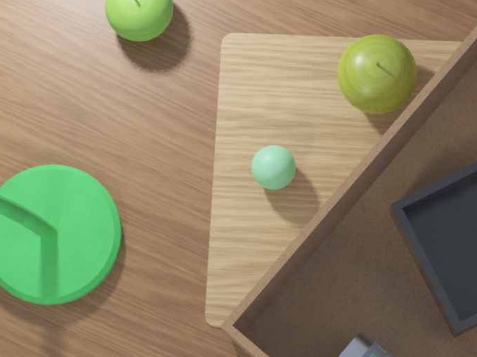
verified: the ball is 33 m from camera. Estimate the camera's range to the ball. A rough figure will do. I think there's been a mix-up: it looks like 1.5 m, not 33 m.
